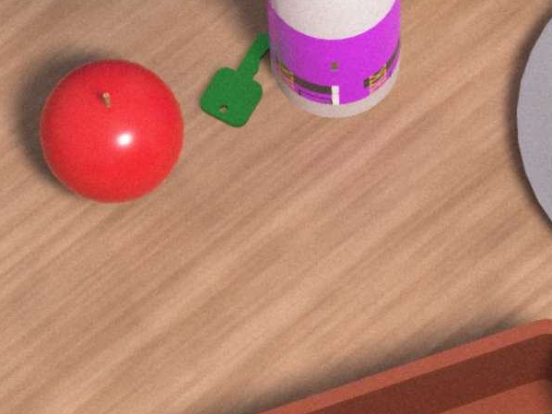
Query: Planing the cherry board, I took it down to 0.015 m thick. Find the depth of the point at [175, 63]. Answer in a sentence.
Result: The camera is 2.04 m from the point at [175, 63].
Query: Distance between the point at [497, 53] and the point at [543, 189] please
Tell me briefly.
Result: About 0.08 m.
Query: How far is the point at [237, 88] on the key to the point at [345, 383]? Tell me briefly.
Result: About 0.15 m.
